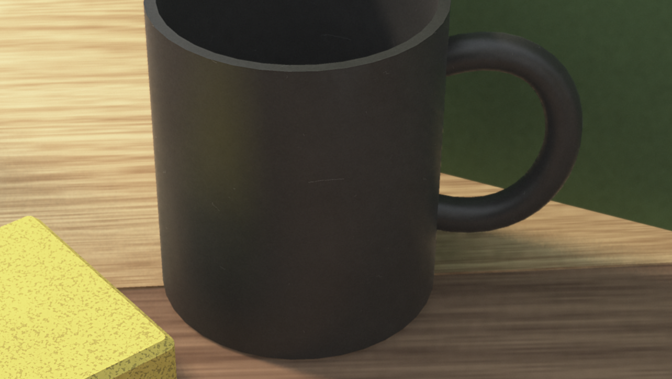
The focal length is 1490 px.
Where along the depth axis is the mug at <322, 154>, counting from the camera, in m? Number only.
0.355
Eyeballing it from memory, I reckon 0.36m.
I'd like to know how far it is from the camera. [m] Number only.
0.355
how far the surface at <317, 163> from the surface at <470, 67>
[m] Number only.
0.051
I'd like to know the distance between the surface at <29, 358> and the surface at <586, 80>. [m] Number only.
0.178
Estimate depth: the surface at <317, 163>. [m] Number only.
0.356
